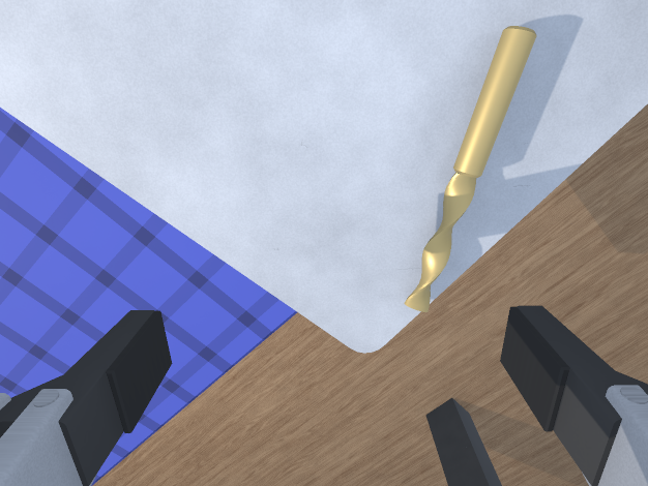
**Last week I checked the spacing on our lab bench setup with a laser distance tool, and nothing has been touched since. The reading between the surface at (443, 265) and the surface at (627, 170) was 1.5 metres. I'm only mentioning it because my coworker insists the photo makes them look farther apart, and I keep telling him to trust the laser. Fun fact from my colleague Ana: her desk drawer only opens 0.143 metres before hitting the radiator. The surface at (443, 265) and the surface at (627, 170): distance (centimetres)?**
From the surface at (443, 265) to the surface at (627, 170) it is 150 cm.

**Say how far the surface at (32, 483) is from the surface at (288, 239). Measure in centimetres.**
Measured in 3D, the distance from the surface at (32, 483) to the surface at (288, 239) is 14 cm.

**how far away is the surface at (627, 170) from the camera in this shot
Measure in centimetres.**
The camera is separated from the surface at (627, 170) by 129.3 cm.

